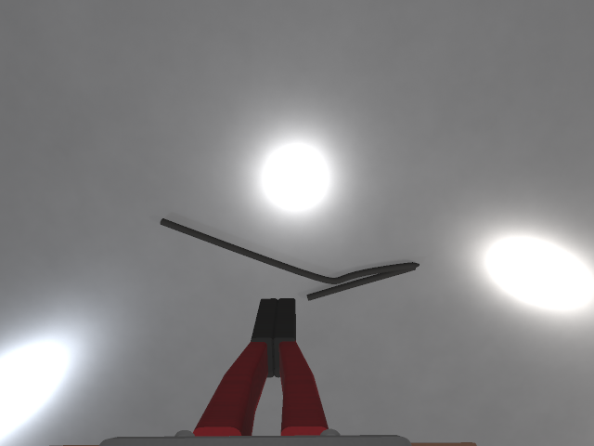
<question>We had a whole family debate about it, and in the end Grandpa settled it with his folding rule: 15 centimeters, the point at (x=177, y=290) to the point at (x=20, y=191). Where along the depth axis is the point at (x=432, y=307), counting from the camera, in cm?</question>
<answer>roughly 26.1 cm</answer>
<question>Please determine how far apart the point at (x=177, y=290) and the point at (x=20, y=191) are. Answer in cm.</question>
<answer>15 cm</answer>
